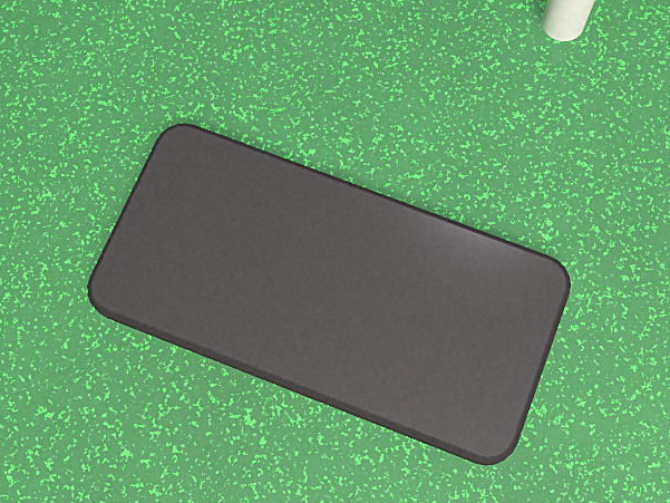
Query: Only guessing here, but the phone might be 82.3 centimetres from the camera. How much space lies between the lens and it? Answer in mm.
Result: 330
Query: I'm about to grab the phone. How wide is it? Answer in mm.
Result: 69
